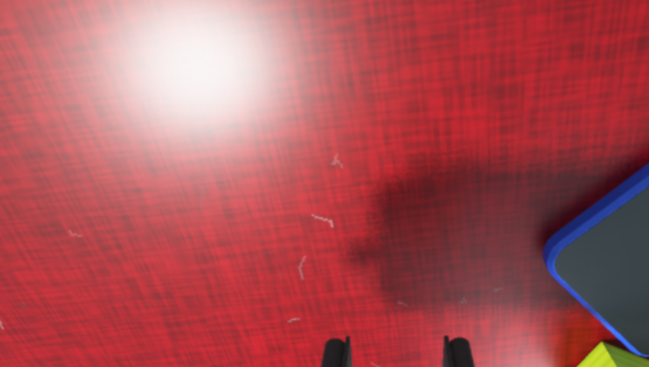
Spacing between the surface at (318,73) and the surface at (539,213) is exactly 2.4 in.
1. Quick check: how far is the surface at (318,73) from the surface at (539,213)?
2.4 in.
